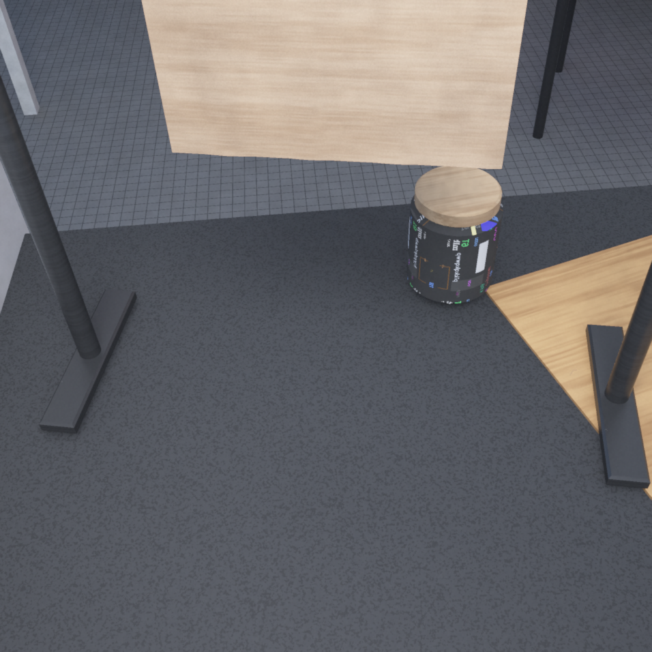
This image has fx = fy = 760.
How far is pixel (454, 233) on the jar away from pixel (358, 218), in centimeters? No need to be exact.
18 centimeters.
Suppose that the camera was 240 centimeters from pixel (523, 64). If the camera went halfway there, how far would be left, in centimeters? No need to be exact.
120 centimeters.
